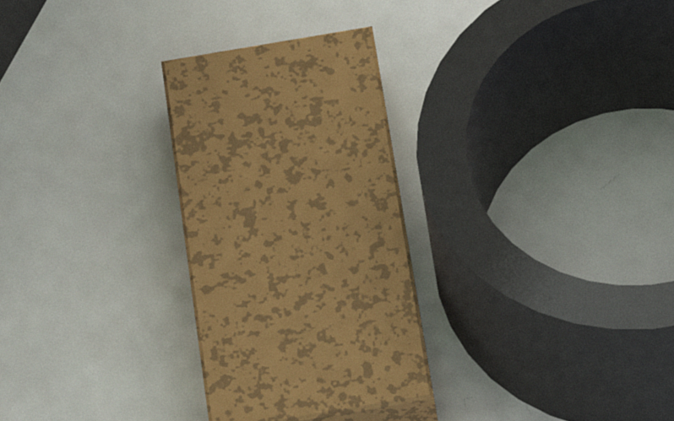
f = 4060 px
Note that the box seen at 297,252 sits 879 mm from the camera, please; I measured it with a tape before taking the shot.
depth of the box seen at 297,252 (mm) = 879
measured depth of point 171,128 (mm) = 899
